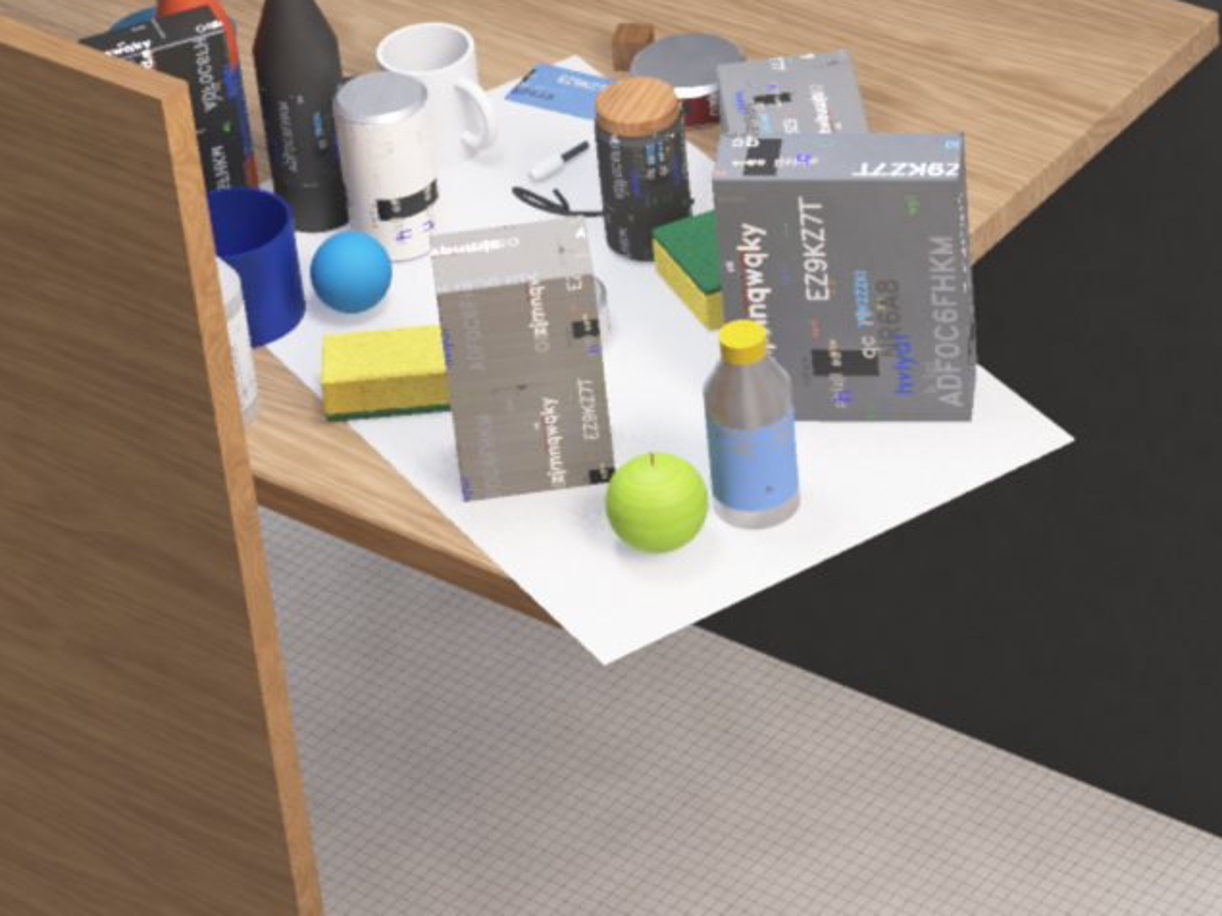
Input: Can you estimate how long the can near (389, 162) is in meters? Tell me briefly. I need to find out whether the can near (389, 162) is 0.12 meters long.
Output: 0.13 meters end to end.
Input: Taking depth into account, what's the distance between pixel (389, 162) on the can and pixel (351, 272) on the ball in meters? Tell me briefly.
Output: It comes to 0.09 meters.
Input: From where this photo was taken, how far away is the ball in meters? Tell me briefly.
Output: Depth: 3.15 meters.
